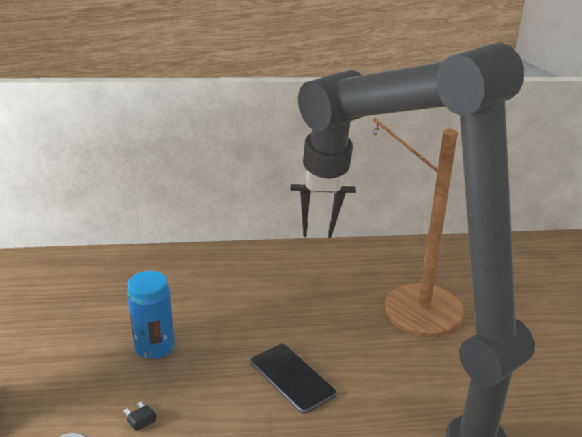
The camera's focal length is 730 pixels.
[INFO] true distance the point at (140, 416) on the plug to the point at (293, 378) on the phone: 9 in
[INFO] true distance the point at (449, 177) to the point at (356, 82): 12 in
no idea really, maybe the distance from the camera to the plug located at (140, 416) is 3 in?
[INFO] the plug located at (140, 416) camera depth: 41 in
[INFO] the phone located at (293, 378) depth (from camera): 45 in
